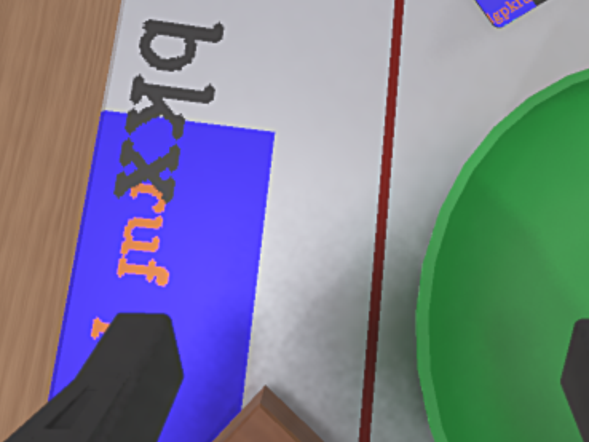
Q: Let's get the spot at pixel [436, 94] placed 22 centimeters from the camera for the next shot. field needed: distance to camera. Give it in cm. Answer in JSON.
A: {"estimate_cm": 19.2}
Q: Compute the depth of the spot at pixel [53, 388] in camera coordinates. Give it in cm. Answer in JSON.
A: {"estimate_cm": 17.5}
